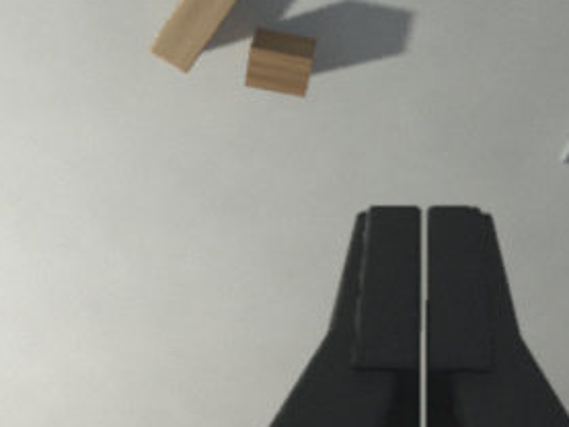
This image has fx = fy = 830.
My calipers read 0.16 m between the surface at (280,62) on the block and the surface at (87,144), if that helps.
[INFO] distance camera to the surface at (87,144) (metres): 0.58
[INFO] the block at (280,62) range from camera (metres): 0.49
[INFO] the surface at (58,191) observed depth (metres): 0.6
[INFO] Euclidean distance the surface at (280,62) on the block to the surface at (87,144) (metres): 0.16
